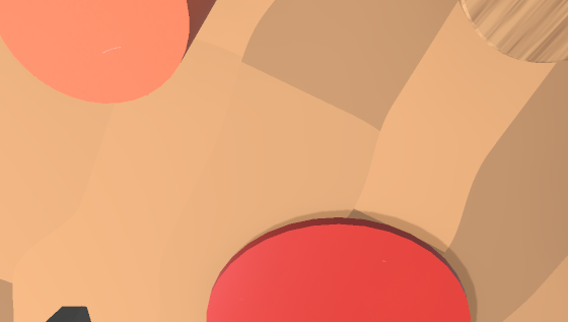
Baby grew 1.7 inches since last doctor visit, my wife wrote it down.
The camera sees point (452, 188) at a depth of 8.2 inches.
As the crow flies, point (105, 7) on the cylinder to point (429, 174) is 4.9 inches.
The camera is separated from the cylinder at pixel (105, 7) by 4.5 inches.
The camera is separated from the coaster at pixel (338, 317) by 9.3 inches.
